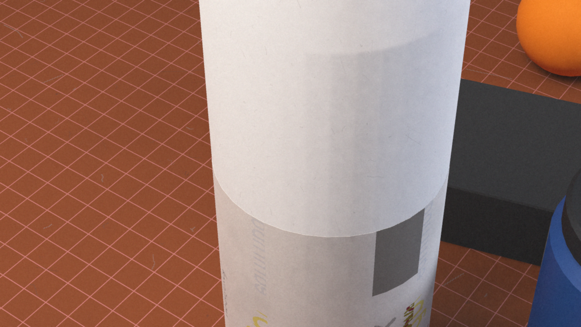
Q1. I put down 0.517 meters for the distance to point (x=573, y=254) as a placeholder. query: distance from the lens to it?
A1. The camera is separated from point (x=573, y=254) by 0.407 meters.

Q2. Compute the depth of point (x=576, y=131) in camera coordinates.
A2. Seen from the camera, point (x=576, y=131) lies at a depth of 0.566 meters.

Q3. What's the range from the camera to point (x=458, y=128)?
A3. In camera coordinates, point (x=458, y=128) has a depth of 0.568 meters.

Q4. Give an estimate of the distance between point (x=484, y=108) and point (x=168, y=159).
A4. The segment joining point (x=484, y=108) and point (x=168, y=159) has a length of 0.185 meters.

